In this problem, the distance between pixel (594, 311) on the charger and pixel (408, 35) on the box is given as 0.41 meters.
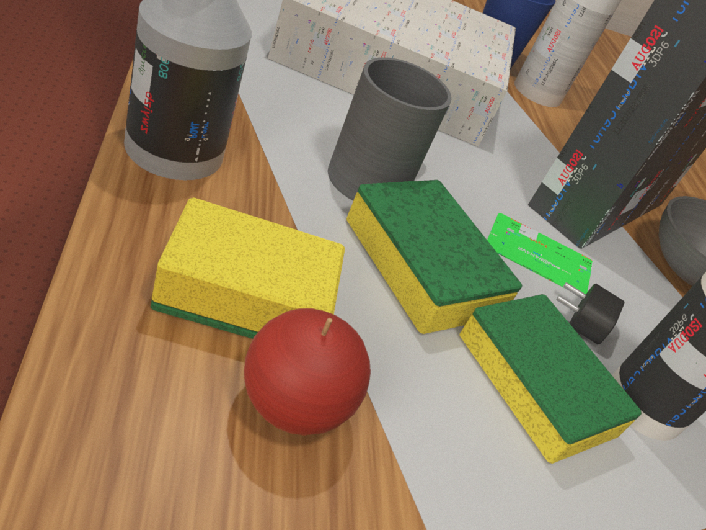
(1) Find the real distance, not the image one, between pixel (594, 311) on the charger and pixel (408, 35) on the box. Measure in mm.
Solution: 410 mm
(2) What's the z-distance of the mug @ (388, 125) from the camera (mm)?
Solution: 645 mm
